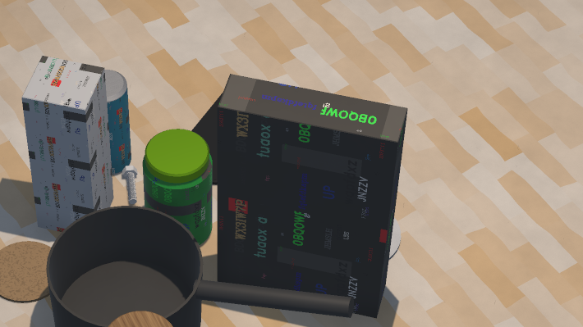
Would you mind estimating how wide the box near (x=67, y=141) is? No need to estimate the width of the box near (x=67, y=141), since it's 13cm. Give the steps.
True size = 13.0 cm (as stated)
Answer: 13.0 cm
